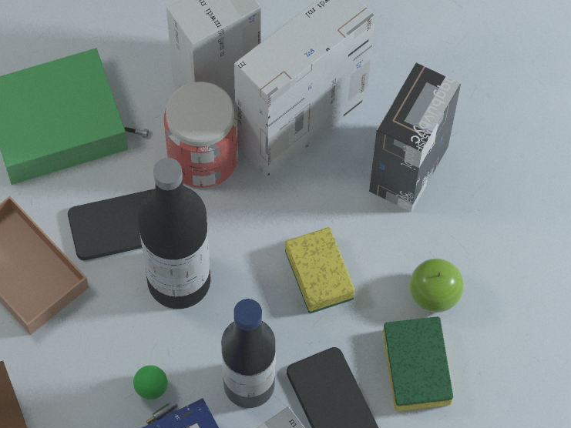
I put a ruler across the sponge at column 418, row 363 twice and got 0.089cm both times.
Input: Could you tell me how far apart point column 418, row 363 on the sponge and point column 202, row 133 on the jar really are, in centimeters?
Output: 37cm
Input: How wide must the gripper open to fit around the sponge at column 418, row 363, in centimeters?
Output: I think there's been a mix-up: it looks like 7cm, not 0.089cm.
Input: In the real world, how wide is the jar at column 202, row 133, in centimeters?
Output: 8cm
